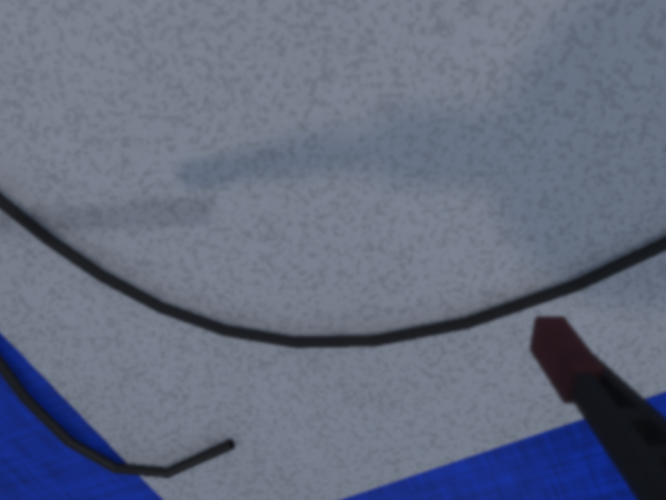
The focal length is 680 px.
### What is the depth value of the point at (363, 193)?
roughly 19.5cm

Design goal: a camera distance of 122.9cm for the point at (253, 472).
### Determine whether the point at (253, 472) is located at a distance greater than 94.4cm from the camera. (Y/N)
N

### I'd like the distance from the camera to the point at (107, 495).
roughly 26.6cm

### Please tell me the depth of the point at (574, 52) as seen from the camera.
roughly 17.6cm

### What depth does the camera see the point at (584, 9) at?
roughly 17cm

